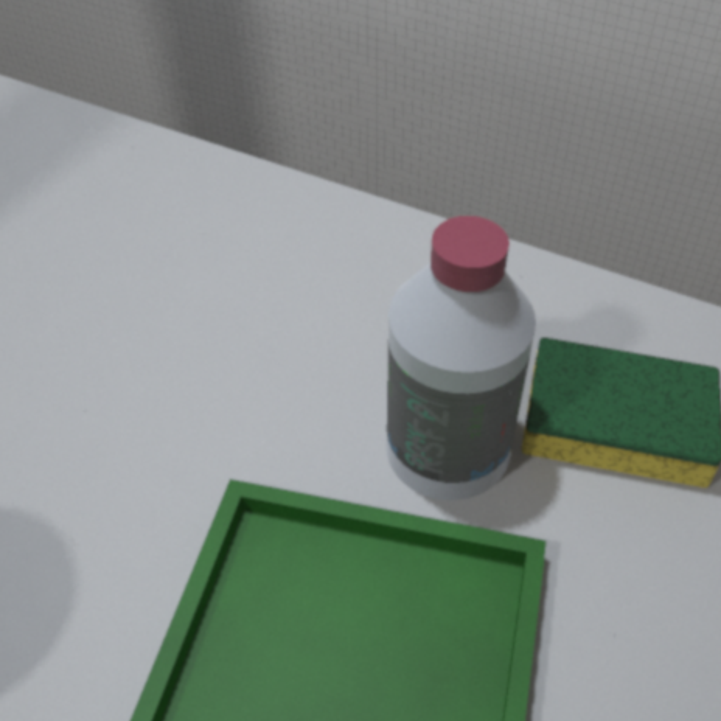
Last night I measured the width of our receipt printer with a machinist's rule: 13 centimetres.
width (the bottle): 6 centimetres.
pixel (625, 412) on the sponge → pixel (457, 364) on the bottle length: 12 centimetres.
